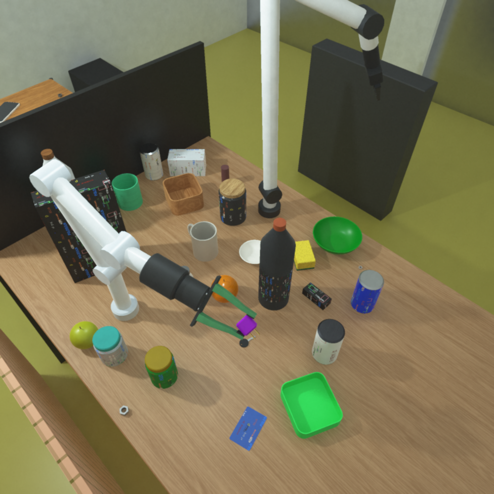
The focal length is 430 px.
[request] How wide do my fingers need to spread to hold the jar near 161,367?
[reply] Approx. 6.6 cm.
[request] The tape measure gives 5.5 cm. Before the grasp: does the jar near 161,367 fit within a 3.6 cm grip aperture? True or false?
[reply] False.
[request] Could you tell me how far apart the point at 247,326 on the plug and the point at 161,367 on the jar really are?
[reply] Approx. 22.7 cm.
